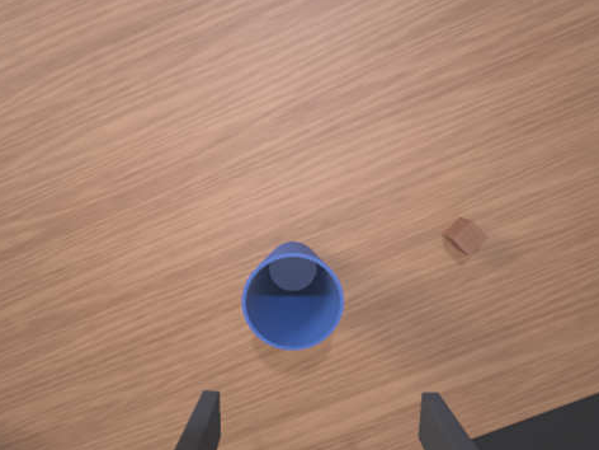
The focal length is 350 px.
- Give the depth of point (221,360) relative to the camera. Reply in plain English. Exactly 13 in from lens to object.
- Point (221,360) sits 13 in from the camera.
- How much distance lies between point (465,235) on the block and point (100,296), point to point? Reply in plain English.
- A straight line from point (465,235) on the block to point (100,296) would be 12.8 in long.
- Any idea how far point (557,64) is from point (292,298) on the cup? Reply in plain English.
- A string stretched from point (292,298) on the cup to point (557,64) would measure 11.6 in.
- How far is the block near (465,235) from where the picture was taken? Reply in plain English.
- The z-distance from the camera to the block near (465,235) is 11.6 in.
